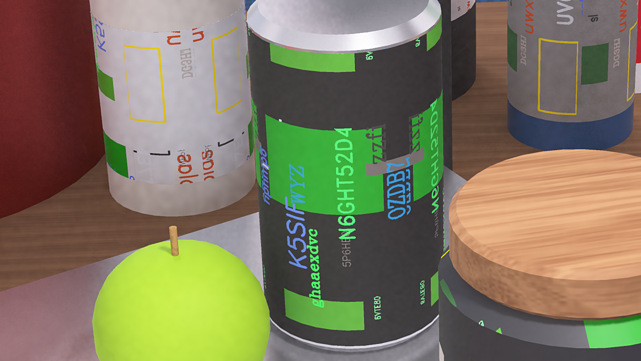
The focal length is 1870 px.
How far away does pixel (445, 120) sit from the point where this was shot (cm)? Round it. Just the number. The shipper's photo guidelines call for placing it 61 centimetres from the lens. 78
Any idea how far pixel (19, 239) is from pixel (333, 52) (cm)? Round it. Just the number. 21
